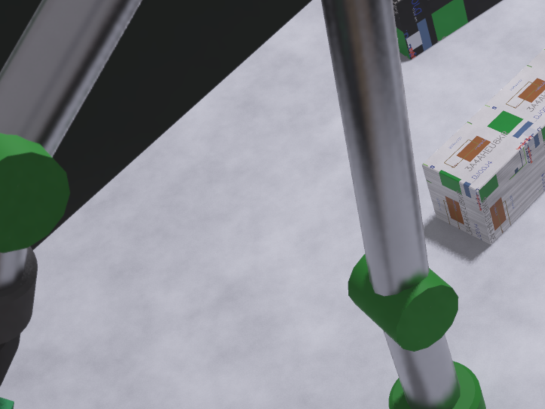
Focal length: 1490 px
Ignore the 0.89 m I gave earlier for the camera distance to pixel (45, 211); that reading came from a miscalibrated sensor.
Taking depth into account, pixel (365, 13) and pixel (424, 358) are 0.314 m apart.
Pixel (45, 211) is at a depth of 0.744 m.
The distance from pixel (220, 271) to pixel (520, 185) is 0.287 m.
